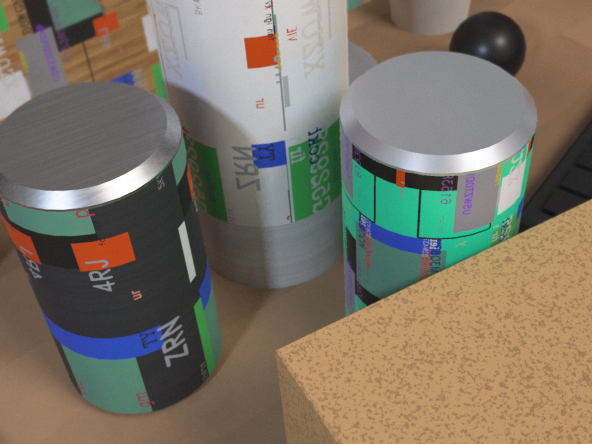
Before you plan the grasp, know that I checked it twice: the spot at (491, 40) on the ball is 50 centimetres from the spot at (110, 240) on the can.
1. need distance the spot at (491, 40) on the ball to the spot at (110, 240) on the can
50 centimetres
